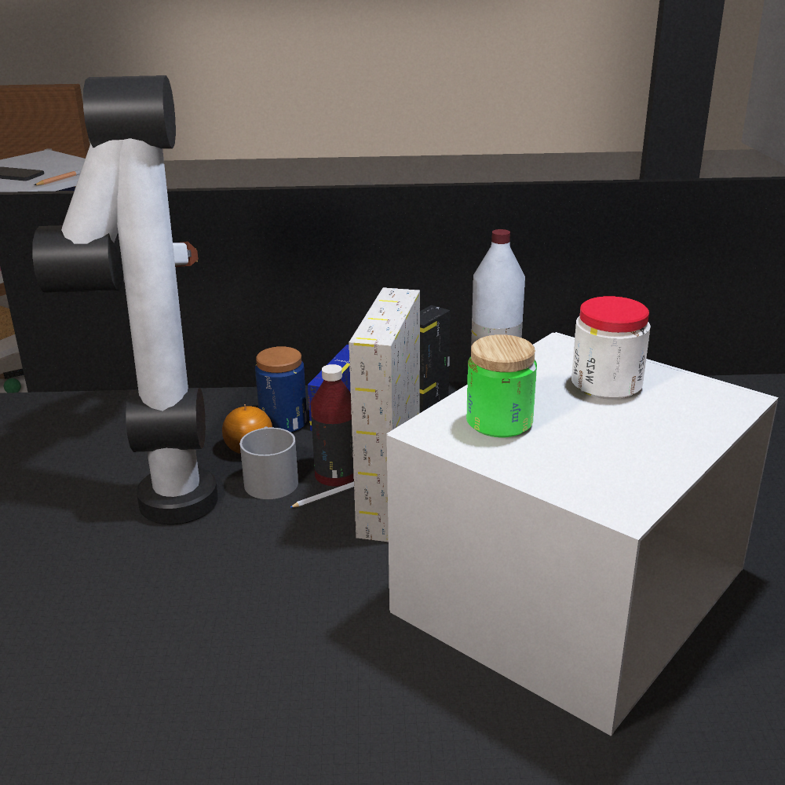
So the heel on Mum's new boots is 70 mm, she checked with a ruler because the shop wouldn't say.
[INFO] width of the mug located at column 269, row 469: 81 mm
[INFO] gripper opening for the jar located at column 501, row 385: 75 mm
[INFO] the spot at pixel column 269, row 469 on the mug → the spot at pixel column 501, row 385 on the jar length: 491 mm
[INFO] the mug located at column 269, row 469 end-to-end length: 115 mm
